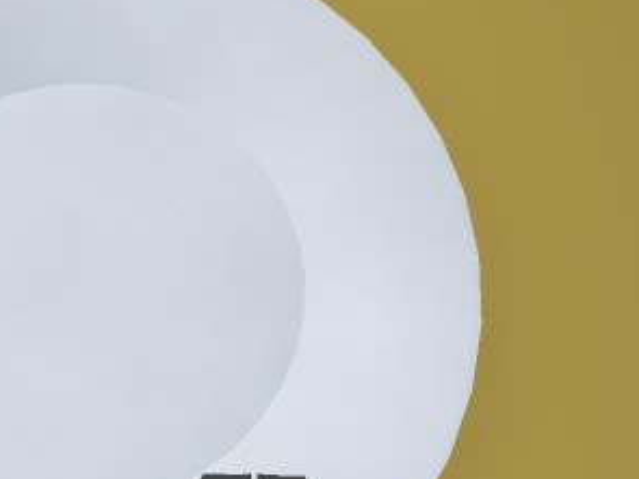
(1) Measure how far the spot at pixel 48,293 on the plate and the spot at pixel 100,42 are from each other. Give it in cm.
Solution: 8.5 centimeters.
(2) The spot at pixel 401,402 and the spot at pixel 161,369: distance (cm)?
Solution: 7 centimeters.
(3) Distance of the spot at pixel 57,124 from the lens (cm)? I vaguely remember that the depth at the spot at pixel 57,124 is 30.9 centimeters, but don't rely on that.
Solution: 30.5 centimeters.
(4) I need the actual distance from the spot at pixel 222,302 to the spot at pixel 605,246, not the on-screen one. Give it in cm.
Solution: 12.5 centimeters.
